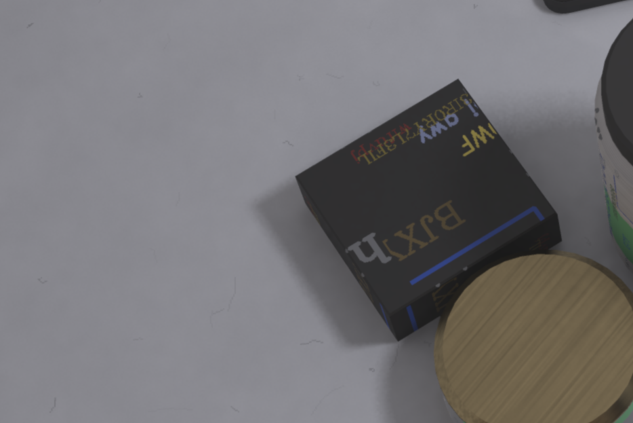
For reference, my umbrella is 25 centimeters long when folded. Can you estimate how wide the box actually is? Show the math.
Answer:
Distance from the camera: about 96.8 cm
Opposite edges: (343, 260), (514, 155)
Size in the image = sqrt((514 - 343)^2 + (260 - 155)^2) = 201 px
Focal length: about 2360 px
Real size = distance from the camera * size in the image / focal length = 96.8 * 201 / 2360 = 8.2 cm
